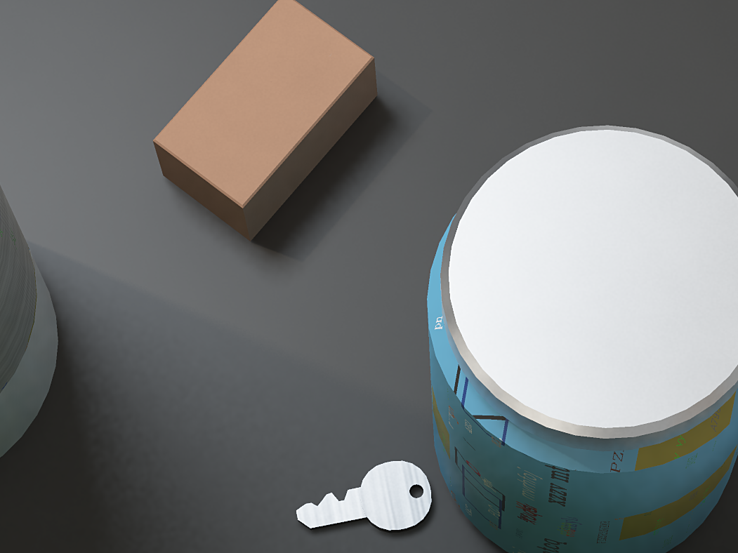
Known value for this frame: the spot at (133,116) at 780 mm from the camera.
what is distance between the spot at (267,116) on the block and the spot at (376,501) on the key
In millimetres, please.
114 mm
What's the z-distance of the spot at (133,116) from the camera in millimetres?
780 mm
